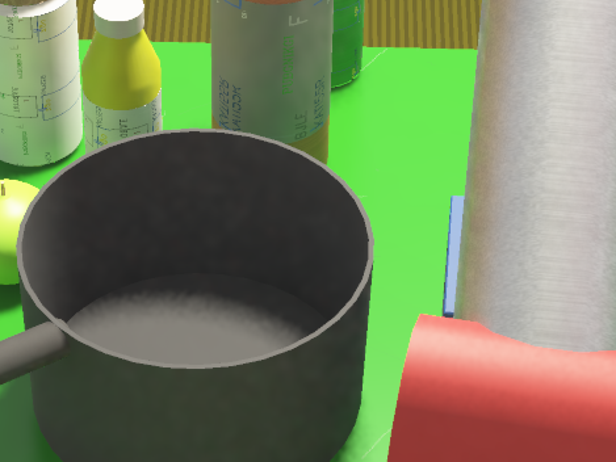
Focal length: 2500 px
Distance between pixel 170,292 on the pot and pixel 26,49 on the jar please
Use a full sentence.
As the crow flies, pixel 170,292 on the pot to pixel 26,49 on the jar is 17.6 cm.
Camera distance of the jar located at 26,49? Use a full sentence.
Relative to the camera, the jar located at 26,49 sits at a depth of 154.7 cm.
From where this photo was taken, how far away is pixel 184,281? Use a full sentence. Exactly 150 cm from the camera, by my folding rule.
The scene depth at pixel 184,281 is 150 cm.
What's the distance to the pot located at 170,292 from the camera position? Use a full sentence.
The pot located at 170,292 sits 149.3 cm from the camera.
